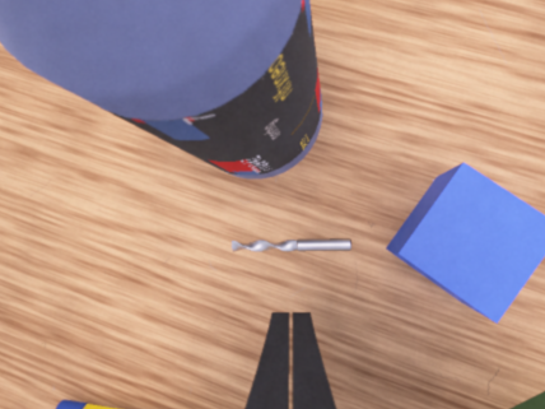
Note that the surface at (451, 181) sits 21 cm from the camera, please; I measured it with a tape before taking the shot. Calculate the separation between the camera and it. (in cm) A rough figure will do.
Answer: 21 cm
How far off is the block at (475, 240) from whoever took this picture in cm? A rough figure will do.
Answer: roughly 21 cm
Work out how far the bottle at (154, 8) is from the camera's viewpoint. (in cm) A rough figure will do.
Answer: roughly 9 cm
